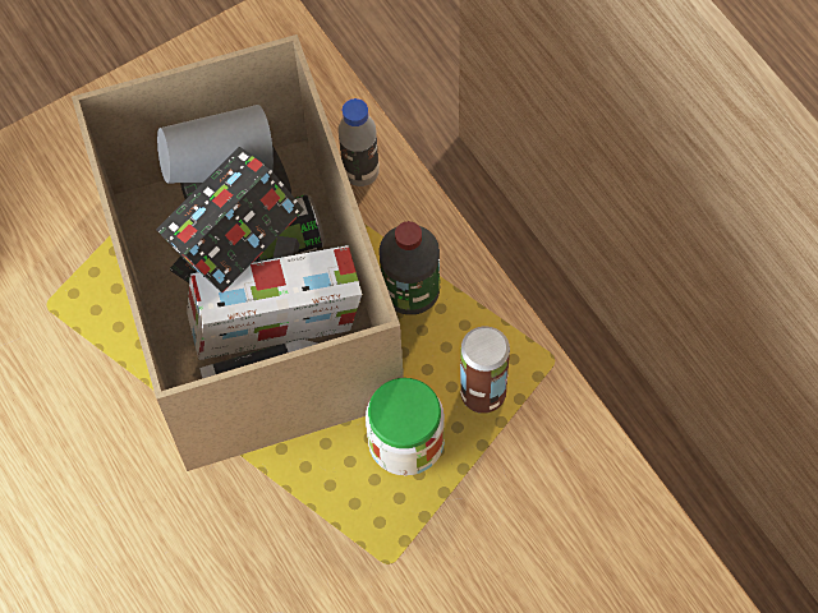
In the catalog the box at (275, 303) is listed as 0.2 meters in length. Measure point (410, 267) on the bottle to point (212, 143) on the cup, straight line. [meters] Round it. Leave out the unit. 0.3
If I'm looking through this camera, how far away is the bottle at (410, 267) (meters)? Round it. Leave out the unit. 2
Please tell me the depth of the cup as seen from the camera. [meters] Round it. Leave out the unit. 1.9
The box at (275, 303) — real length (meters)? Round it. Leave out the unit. 0.2
